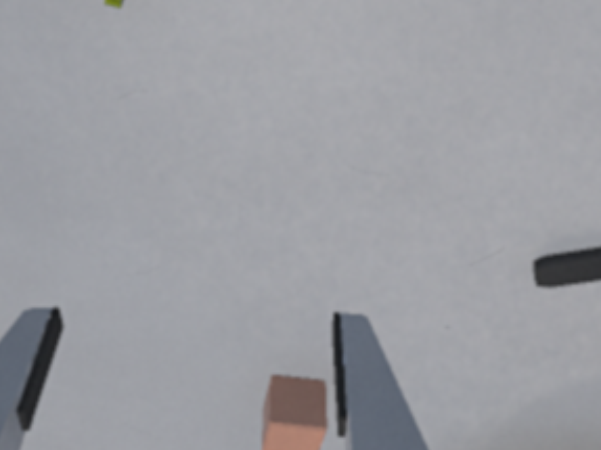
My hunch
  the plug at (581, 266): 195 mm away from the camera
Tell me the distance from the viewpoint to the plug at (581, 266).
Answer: 350 mm
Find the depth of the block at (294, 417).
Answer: 407 mm
